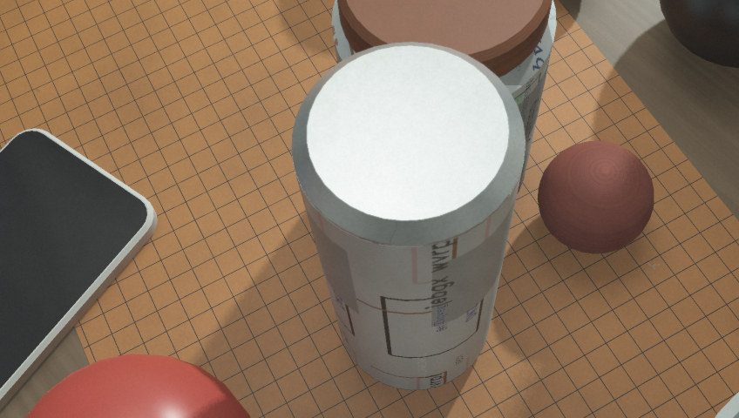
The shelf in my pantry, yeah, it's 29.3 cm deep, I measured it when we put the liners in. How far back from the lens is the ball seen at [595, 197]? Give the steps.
Physical size ≈ 3.8 cm
Edge pixels: (555, 237), (636, 157)
Size in pixels = √((636 - 555)² + (237 - 157)²) = 114 px
Focal length ≈ 890 px
Distance from the camera = focal length · physical size / size in pixels = 890 · 3.8 / 114 = 29.7 cm
